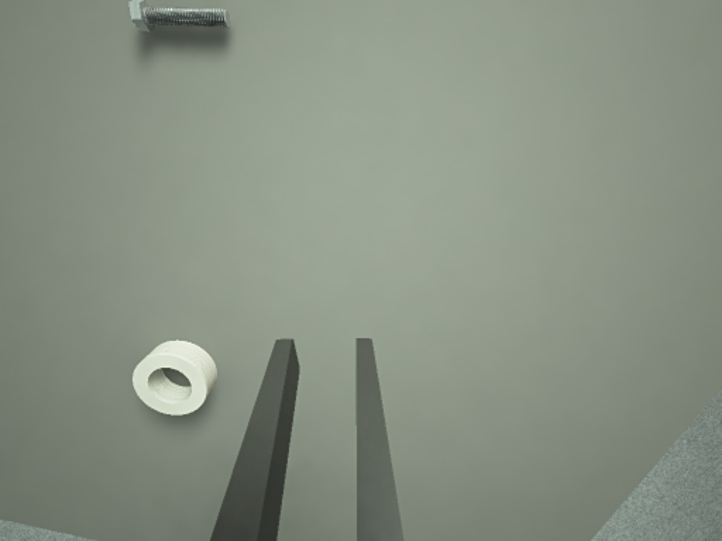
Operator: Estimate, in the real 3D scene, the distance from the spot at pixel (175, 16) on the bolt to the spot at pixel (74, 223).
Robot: 148 millimetres
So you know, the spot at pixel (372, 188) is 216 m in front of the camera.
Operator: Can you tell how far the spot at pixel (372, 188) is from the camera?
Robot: I think there's been a mix-up: it looks like 216 millimetres, not 216 m.
